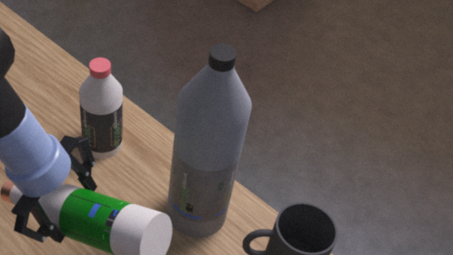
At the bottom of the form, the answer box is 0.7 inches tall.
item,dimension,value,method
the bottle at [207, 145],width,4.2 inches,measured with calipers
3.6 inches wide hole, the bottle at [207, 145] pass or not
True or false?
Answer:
false
